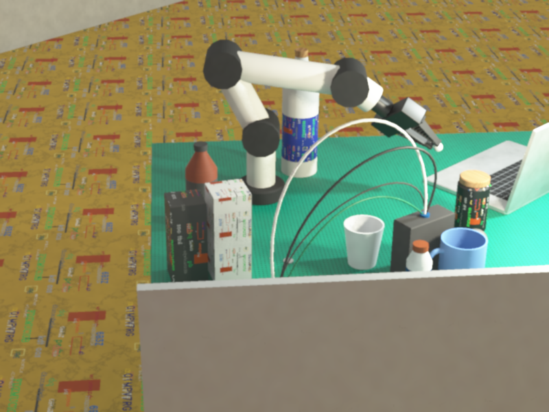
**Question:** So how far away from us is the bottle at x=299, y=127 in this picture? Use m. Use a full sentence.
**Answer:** The z-distance from the camera to the bottle at x=299, y=127 is 2.42 m.

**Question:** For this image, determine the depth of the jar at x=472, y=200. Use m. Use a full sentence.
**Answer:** The range from the camera to the jar at x=472, y=200 is 2.18 m.

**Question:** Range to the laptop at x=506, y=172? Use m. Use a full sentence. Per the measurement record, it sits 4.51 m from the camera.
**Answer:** The distance between the lens and the laptop at x=506, y=172 is 4.51 m.

